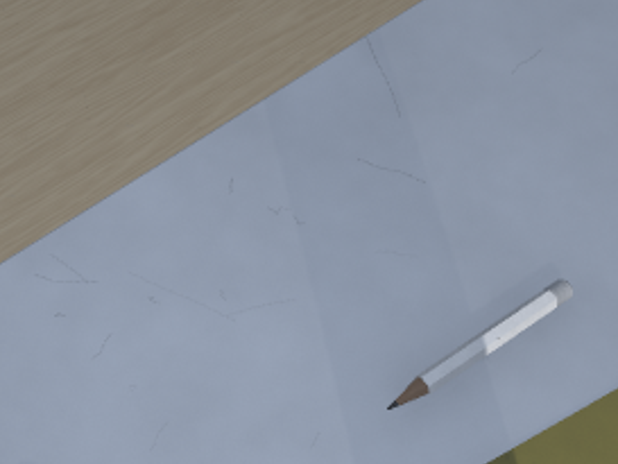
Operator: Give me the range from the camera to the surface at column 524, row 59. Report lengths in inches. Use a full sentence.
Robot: The surface at column 524, row 59 sits 14.5 inches from the camera.
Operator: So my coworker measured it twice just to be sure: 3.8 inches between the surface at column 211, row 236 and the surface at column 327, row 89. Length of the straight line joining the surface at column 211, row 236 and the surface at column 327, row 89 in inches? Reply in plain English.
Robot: Straight-line distance, the surface at column 211, row 236 to the surface at column 327, row 89: 3.8 inches.
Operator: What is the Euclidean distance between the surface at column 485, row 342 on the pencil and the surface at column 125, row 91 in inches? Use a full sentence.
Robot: The straight-line distance between the surface at column 485, row 342 on the pencil and the surface at column 125, row 91 is 43.8 inches.
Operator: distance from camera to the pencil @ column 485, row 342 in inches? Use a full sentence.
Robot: The camera sees the pencil @ column 485, row 342 at a depth of 11.1 inches.
